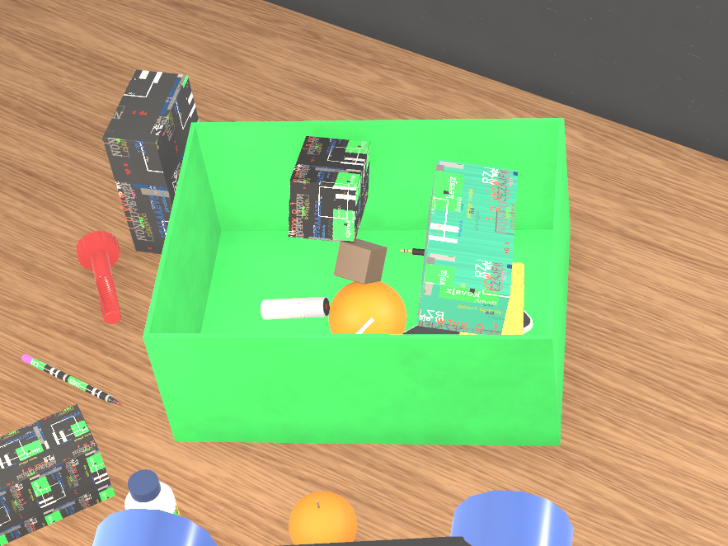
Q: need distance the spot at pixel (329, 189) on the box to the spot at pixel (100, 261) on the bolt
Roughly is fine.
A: 0.3m
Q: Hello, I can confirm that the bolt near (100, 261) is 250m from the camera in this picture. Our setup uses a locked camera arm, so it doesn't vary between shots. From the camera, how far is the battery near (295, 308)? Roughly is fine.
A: 2.1m
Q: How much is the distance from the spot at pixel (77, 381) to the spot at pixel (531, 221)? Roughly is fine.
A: 0.5m
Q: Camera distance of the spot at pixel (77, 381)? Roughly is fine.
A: 2.2m
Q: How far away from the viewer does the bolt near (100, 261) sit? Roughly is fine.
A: It looks closer to 2.2m, so I'd double-check that 250m.
